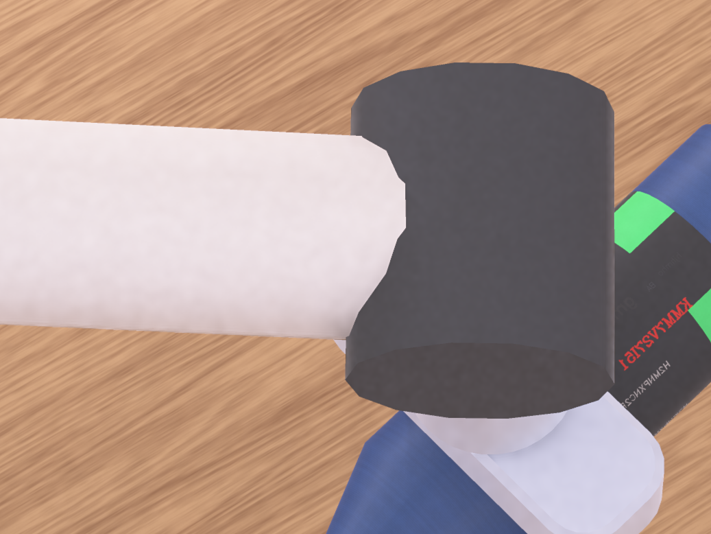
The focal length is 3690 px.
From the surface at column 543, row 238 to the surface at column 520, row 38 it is 702 millimetres.
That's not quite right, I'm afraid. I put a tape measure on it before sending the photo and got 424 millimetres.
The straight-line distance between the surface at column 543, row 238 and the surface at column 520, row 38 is 424 millimetres.
